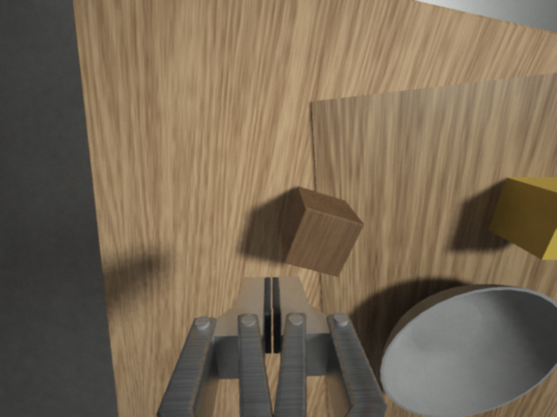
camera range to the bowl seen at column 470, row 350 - 12 inches
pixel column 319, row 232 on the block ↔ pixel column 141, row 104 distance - 7 inches
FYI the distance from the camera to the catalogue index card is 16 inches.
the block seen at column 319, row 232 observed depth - 7 inches
